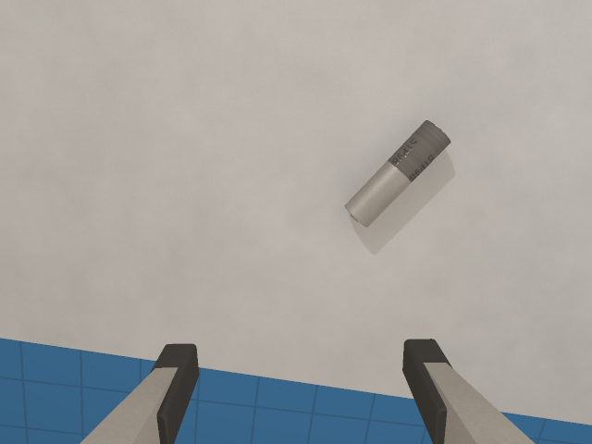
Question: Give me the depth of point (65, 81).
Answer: 223mm

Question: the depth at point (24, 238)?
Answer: 248mm

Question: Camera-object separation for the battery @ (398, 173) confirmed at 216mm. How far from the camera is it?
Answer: 216mm

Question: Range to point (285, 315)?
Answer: 260mm

